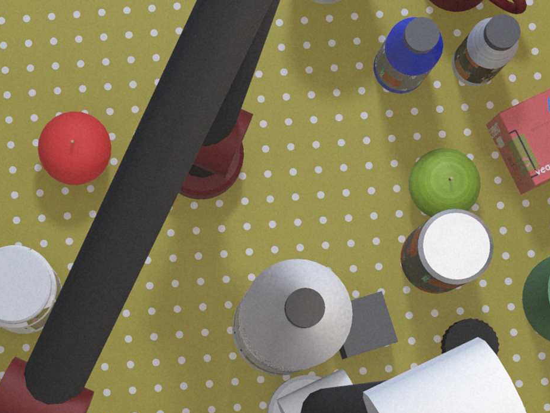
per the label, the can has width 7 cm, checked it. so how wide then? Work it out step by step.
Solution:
True size = 7.0 cm (from the question)
Answer: 7.0 cm
